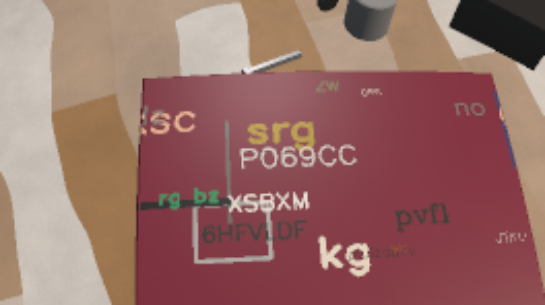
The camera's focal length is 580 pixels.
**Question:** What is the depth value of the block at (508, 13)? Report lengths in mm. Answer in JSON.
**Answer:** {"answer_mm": 292}

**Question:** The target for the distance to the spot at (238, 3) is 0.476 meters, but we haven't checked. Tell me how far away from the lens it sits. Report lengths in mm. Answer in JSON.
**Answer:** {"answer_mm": 328}

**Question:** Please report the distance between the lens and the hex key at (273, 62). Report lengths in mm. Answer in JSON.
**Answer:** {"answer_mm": 302}

